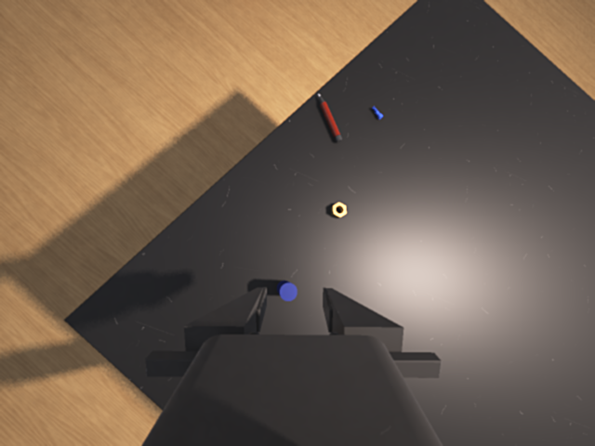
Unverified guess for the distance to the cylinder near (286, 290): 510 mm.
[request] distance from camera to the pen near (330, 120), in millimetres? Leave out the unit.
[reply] 350
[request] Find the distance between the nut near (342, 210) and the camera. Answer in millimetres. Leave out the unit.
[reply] 331
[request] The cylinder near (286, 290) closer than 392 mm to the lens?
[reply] Yep.
